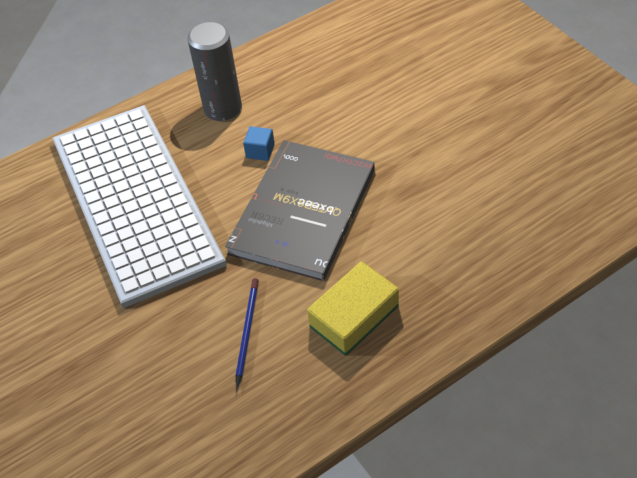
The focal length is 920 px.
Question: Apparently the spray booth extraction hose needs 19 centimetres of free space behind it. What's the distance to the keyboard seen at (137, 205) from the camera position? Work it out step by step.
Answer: True span ≈ 12.8 cm
Edges: (88, 223), (185, 182)
Apparent span = √((185 − 88)² + (223 − 182)²) = 105 px
Distance from the camera = focal length × true span / apparent span = 920 × 12.8 / 105 = 112.2 cm
